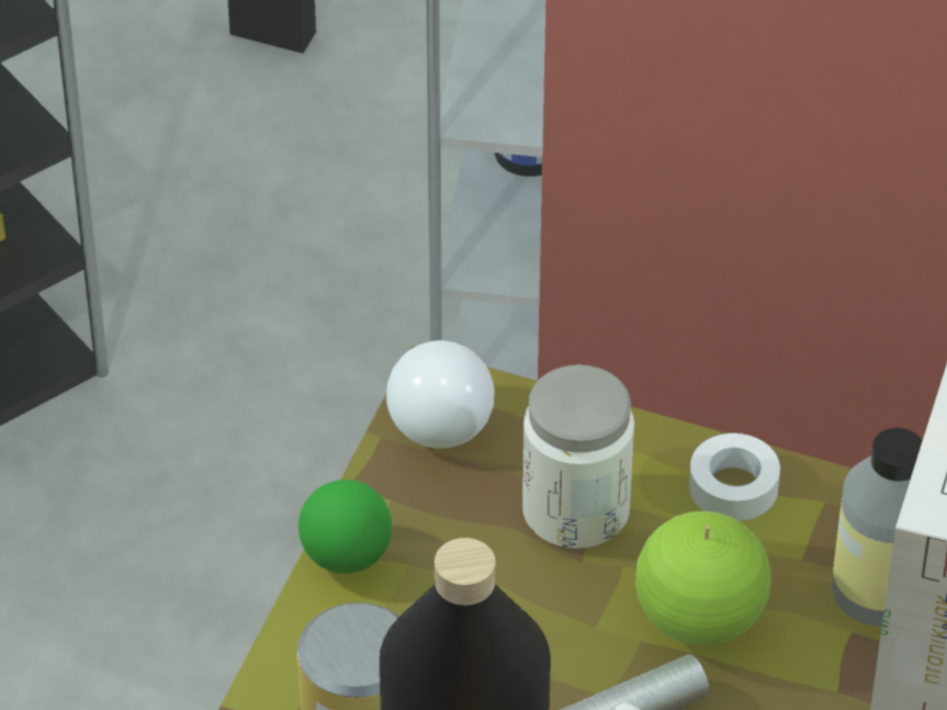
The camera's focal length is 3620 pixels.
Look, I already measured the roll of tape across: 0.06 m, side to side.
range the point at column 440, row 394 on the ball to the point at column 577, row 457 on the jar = 0.13 m
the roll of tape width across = 0.06 m
